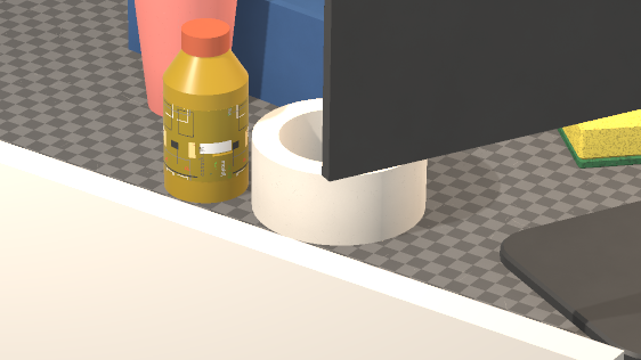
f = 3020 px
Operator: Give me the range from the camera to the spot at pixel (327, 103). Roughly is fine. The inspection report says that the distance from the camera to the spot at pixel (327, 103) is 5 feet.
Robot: 5 feet.
